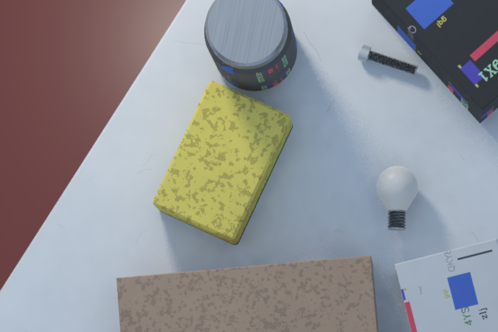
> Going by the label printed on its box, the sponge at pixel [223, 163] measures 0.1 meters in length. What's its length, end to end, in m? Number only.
0.1
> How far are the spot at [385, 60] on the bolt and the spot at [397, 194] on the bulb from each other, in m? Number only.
0.1
